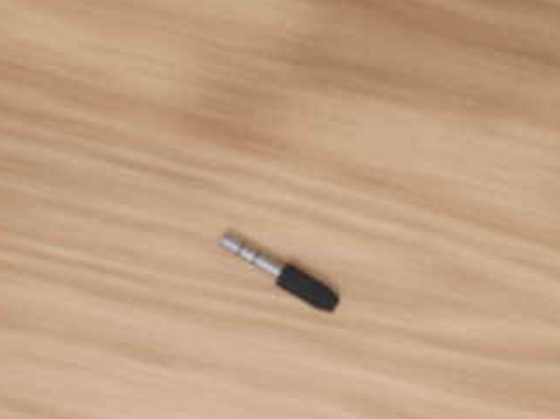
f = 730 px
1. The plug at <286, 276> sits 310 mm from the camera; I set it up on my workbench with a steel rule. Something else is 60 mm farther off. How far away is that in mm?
Going by the figure you gave, it's 370 mm.
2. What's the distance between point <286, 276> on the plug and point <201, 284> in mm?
I get 40 mm.
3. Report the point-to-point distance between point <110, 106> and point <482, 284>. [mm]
Straight line: 180 mm.
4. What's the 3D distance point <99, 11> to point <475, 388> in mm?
233 mm
